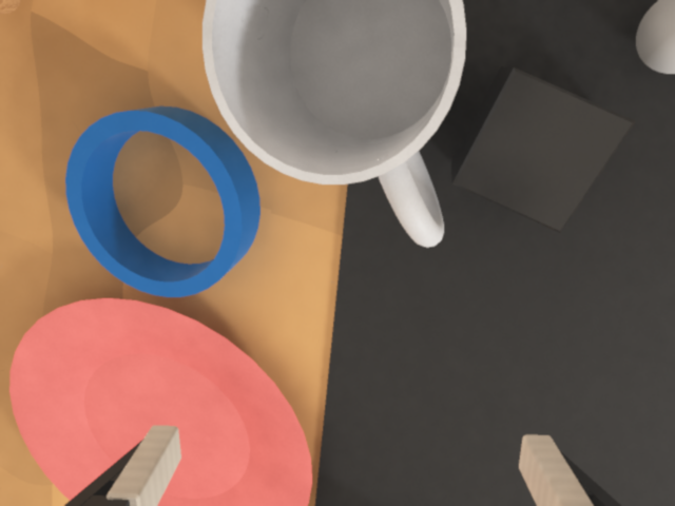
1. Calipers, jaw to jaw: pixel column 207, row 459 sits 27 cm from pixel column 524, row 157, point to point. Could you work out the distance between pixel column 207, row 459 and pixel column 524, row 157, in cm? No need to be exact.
27
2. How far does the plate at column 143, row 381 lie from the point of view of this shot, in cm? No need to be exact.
29
